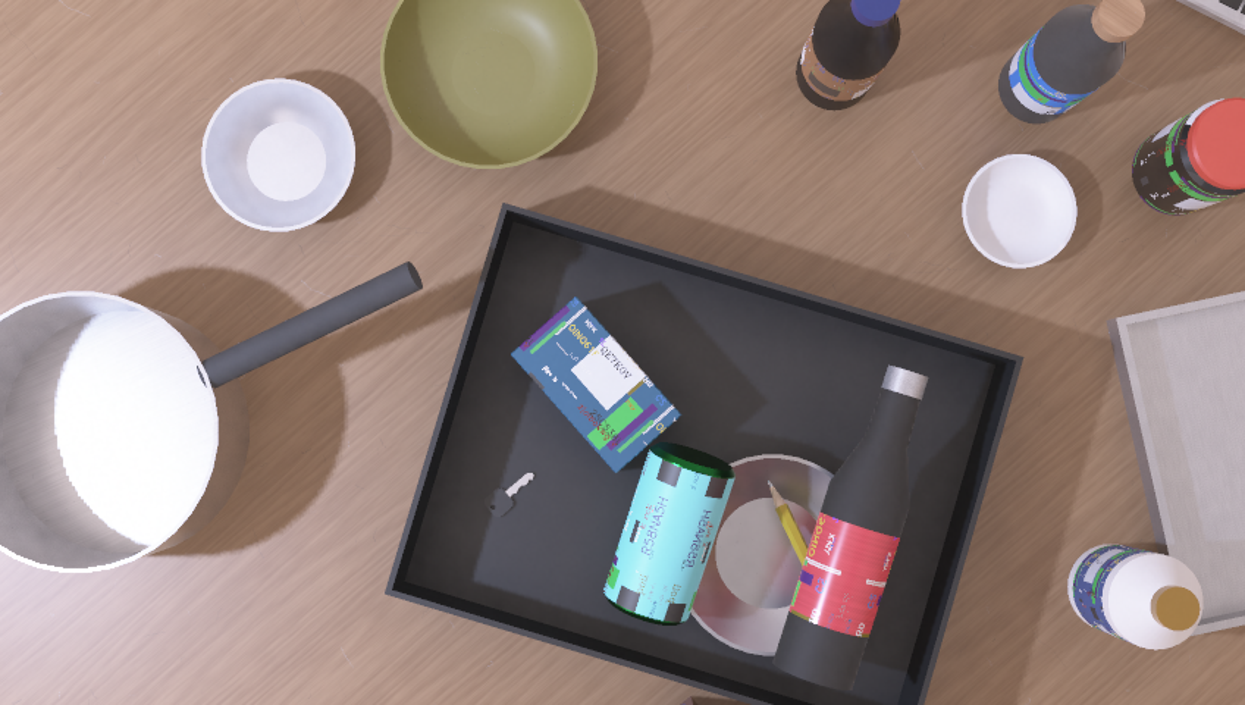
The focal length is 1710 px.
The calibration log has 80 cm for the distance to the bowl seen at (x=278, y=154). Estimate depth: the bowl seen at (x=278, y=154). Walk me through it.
Distance ≈ 80.0 cm (given)
So the depth is 80.0 cm.
